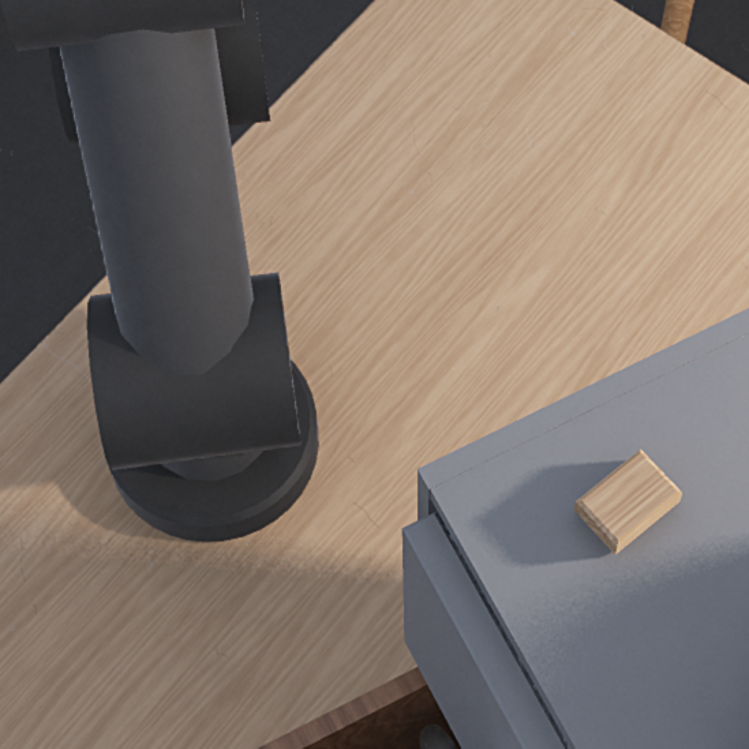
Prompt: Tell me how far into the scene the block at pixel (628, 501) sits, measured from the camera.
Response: 57.9 cm

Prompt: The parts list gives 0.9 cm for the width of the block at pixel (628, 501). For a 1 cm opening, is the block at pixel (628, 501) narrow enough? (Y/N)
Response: Y

